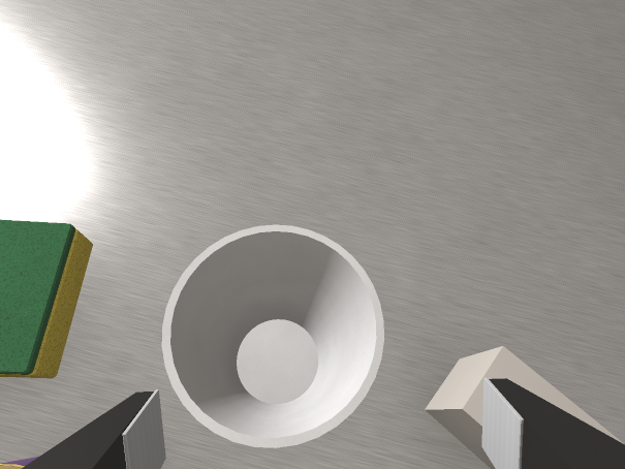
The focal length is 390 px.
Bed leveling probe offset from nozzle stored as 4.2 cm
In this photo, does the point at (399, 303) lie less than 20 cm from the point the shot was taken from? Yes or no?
no
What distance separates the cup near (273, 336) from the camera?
~25 cm
